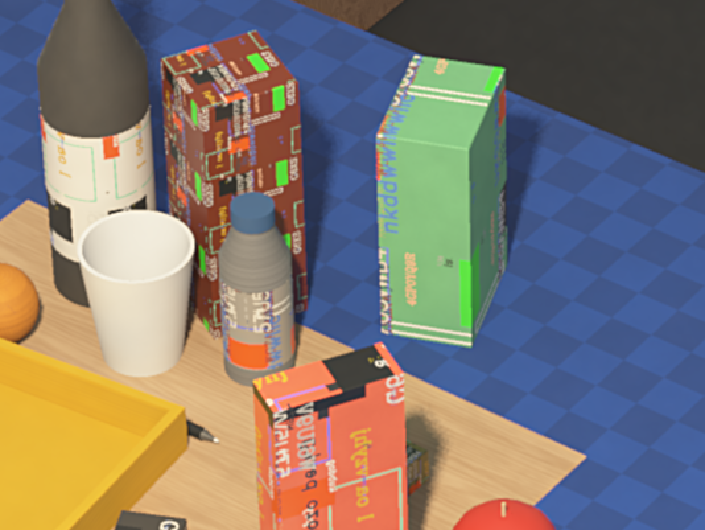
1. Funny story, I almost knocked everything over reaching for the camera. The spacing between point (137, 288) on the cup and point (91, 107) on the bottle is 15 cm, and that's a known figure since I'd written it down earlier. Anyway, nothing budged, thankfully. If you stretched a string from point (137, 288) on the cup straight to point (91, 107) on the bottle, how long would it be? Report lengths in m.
0.15 metres
